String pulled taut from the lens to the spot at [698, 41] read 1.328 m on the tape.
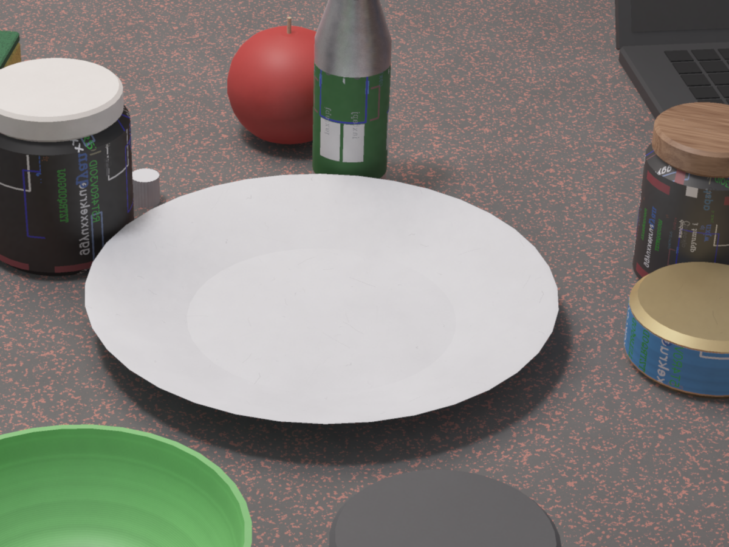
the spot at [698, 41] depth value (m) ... 1.328
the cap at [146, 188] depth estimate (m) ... 1.127
